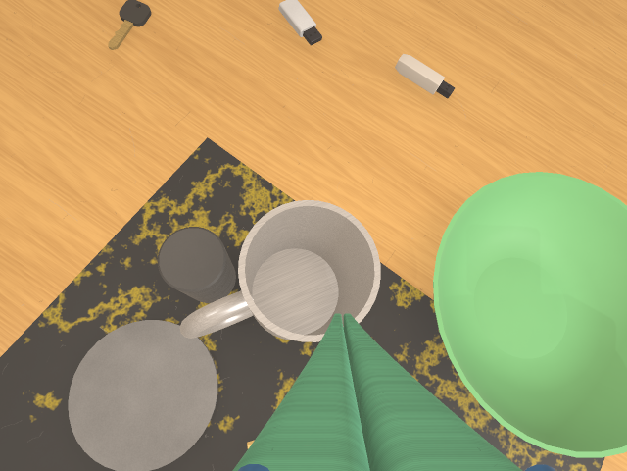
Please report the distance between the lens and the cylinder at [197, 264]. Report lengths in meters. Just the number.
0.192
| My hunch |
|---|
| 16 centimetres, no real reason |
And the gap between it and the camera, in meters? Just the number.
0.192
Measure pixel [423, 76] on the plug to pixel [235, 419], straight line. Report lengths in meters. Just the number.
0.294
